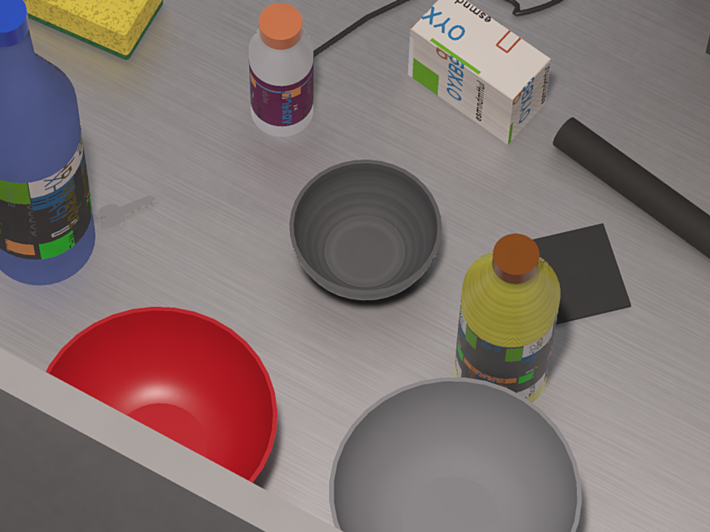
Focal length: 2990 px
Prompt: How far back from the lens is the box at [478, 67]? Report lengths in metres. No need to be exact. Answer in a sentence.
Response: The z-distance from the camera to the box at [478, 67] is 2.1 m.

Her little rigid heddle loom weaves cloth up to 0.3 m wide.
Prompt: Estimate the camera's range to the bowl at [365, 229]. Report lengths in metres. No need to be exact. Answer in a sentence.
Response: The camera sees the bowl at [365, 229] at a depth of 2.1 m.

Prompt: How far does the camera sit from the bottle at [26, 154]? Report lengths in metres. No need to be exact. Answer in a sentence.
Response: Measured from the camera, the bottle at [26, 154] is 1.9 m away.

